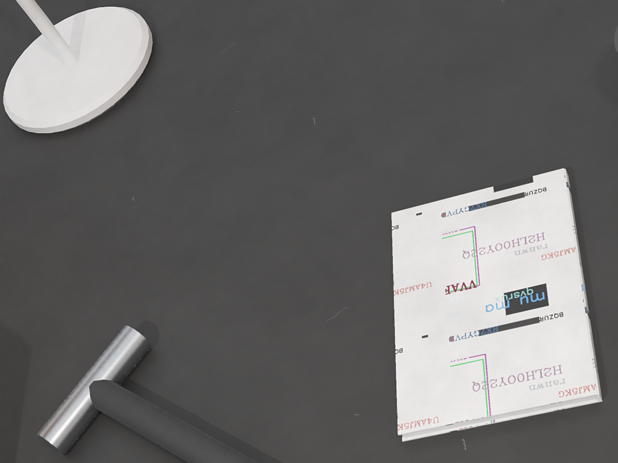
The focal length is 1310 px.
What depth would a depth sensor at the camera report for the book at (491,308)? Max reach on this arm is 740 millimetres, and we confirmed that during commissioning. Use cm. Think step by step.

Real span: about 14.1 cm
Endpoints: (394, 318), (585, 289)
Span in the image = sqrt((585 - 394)^2 + (318 - 289)^2) = 193 px
Depth = focal length * real span / span in the image = 1310 * 14.1 / 193 = 95.7 cm
